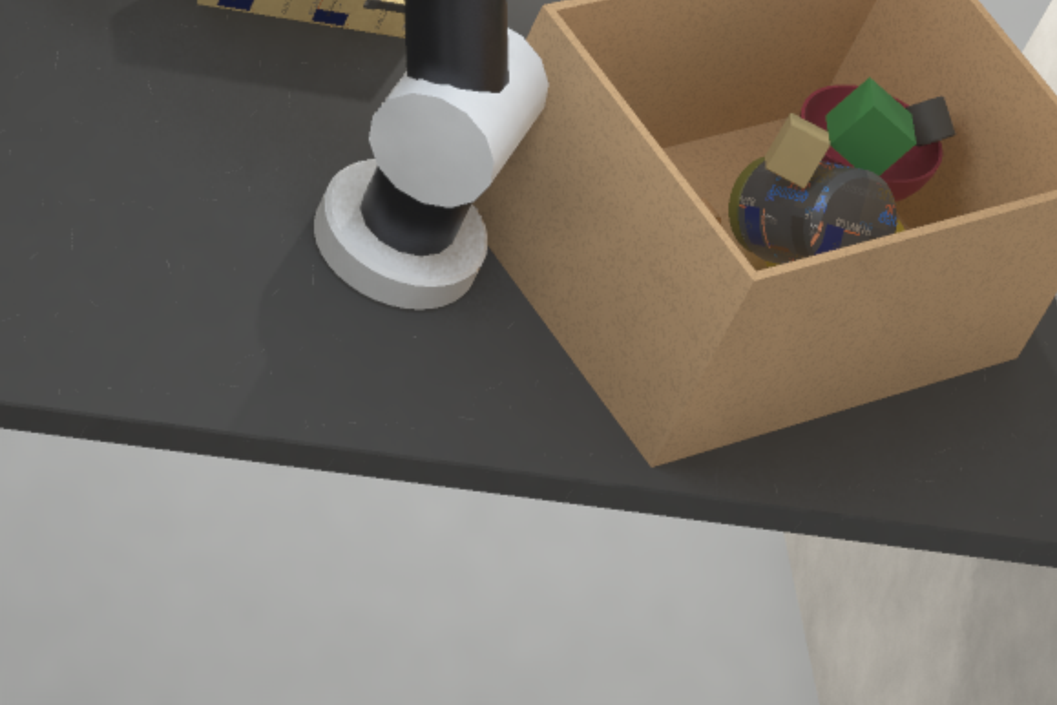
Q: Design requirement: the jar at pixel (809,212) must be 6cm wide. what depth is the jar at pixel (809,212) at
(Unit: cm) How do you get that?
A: Physical span ~ 6.9 cm
Edges: (810, 256), (815, 170)
Apparent span = sqrt((815 - 810)**2 + (256 - 170)**2) = 86 px
Focal length ~ 5040 px
Depth = focal length * physical span / apparent span = 5040 * 6.9 / 86 = 404.4 cm
